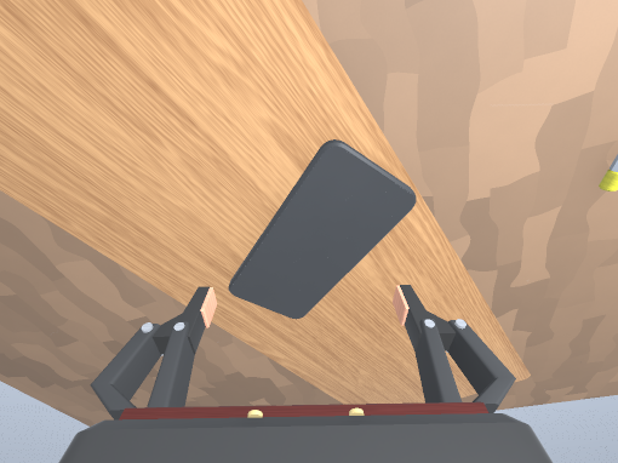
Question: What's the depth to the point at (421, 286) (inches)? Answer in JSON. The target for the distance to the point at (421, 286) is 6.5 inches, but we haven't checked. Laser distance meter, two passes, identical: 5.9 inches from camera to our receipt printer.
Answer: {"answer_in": 8.7}

